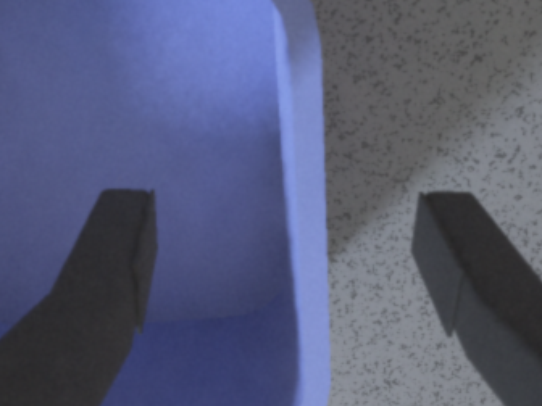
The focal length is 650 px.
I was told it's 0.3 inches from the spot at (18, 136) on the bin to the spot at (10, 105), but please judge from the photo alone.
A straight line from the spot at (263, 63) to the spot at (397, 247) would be 2.9 inches long.
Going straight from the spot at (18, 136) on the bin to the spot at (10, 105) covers 0.4 inches.
